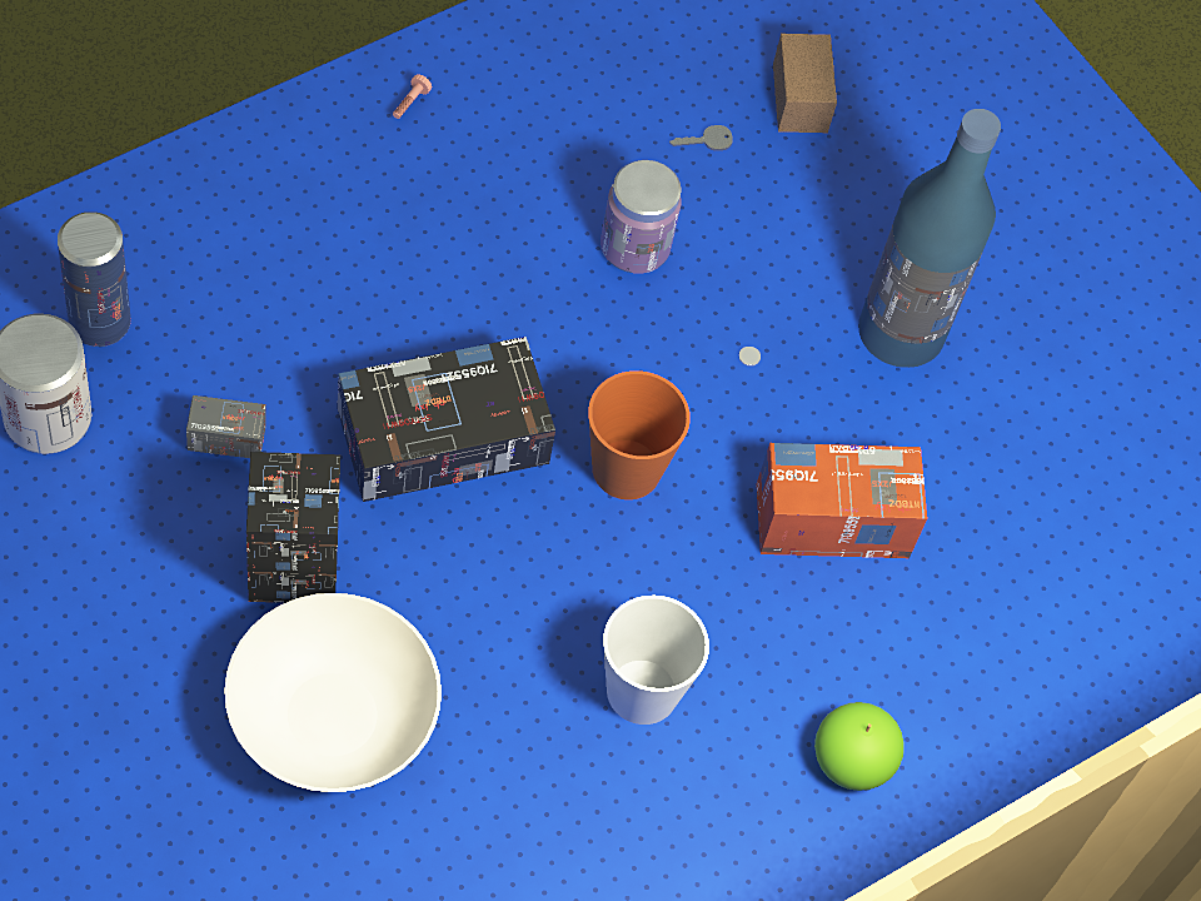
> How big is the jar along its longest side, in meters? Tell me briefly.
Maybe 0.1 meters.
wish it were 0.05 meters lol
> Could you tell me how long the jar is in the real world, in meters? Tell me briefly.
It measures roughly 0.1 meters.
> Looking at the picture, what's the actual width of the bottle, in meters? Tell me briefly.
Approximately 0.08 meters.
